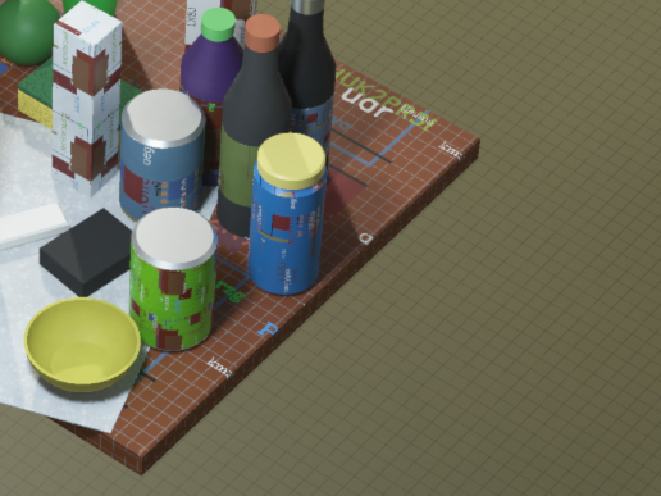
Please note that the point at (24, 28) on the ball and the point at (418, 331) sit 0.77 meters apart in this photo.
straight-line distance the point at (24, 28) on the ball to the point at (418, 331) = 0.77 meters
